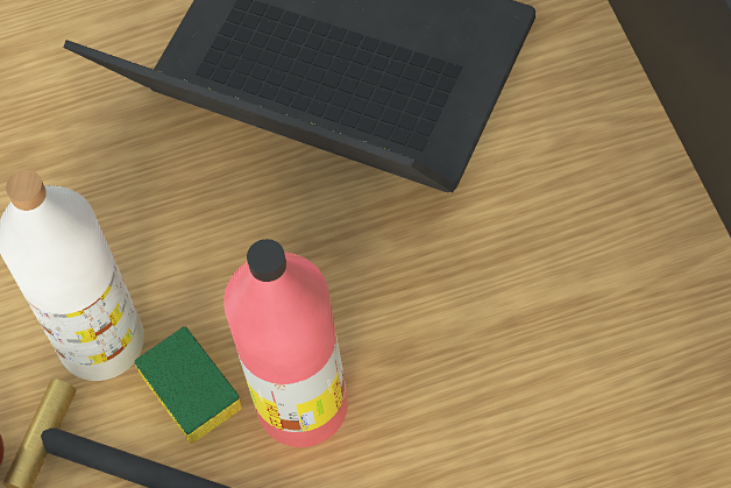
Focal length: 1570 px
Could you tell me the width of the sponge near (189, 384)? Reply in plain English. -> Maybe 0.06 m.
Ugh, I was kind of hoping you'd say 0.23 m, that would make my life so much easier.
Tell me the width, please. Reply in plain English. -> Something like 0.06 m.
